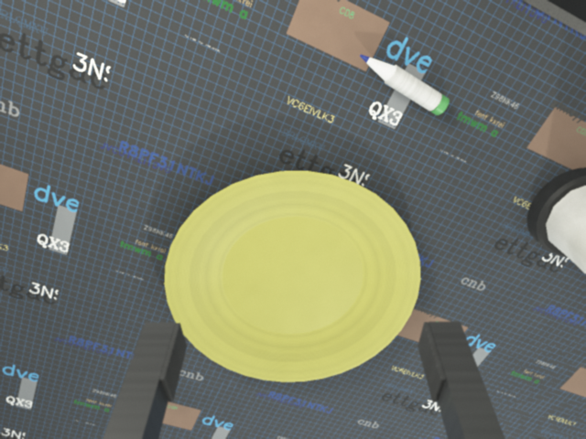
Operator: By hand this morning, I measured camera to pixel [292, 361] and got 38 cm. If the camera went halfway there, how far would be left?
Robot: 19 cm
